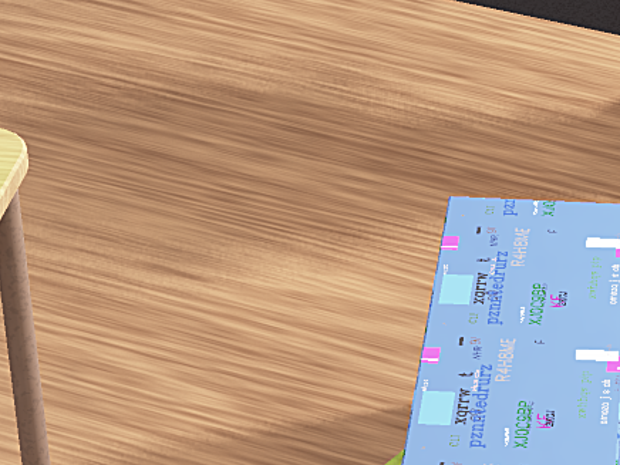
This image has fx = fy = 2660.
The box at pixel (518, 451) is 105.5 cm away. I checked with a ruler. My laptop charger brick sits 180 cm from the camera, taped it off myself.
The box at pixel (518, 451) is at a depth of 105.5 cm.
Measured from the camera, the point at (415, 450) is 105.9 cm away.
